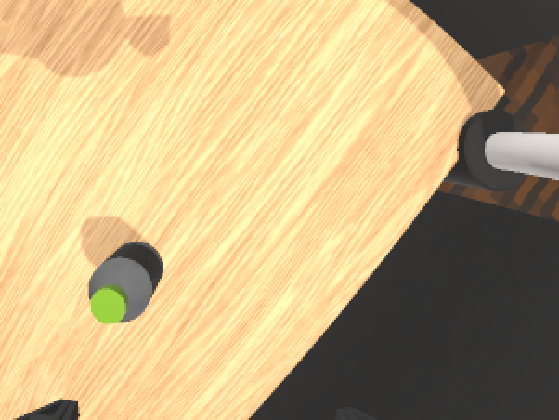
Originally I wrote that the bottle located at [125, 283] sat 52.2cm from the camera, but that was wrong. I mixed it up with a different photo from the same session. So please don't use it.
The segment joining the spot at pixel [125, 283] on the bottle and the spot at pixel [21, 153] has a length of 20.9cm.
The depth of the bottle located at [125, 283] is 37.8cm.
